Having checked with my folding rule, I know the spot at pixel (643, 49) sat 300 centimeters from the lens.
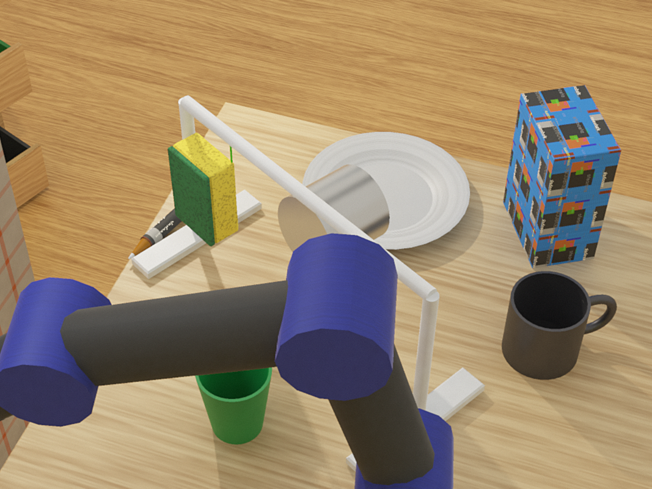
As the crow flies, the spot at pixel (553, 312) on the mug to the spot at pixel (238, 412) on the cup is 36.4 centimeters.
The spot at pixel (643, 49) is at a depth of 300 centimeters.
